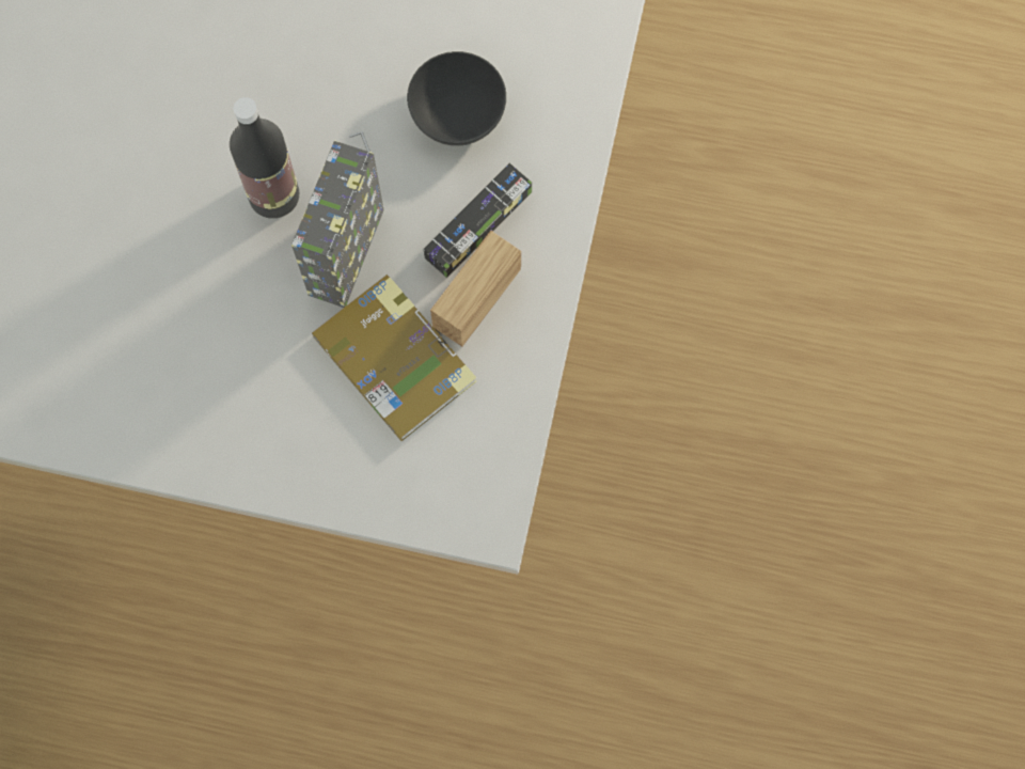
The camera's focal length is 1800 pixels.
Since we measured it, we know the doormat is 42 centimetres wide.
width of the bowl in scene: 14 centimetres.
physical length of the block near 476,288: 16 centimetres.
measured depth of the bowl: 268 centimetres.
